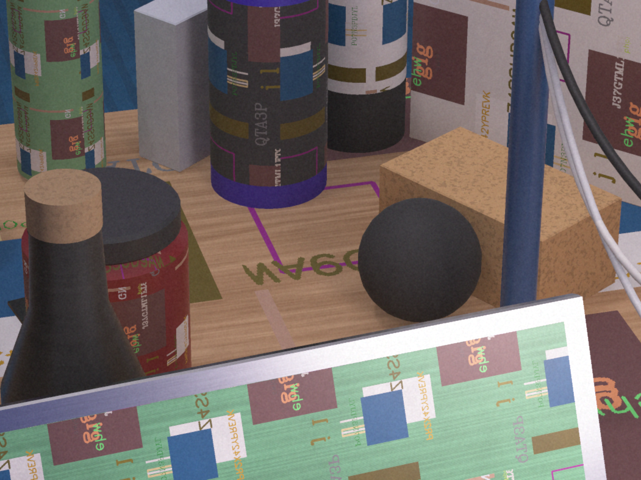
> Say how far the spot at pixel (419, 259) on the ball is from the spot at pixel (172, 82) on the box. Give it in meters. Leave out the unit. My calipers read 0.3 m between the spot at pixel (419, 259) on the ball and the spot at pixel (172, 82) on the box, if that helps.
0.3
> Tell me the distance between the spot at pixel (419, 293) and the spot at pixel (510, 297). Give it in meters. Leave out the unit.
0.117
